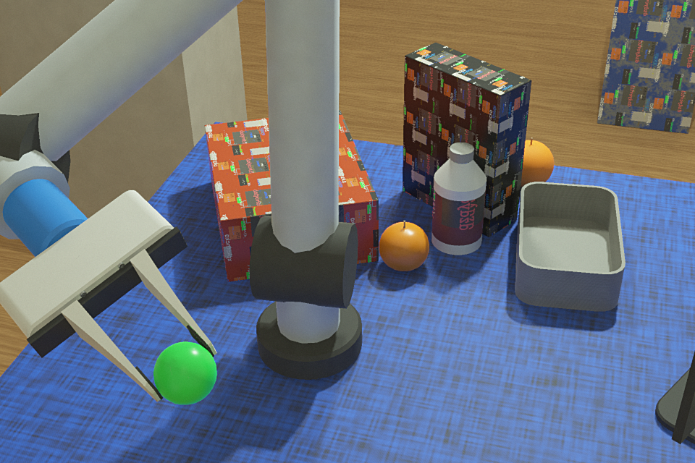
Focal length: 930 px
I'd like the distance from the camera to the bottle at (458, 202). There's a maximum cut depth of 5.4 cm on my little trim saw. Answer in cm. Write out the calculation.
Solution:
Actual span ~ 14.8 cm
Opposite edges: (454, 254), (462, 142)
Span in the image = sqrt((462 - 454)**2 + (254 - 142)**2) = 112 px
Distance = focal length * actual span / span in the image = 930 * 14.8 / 112 = 122.9 cm
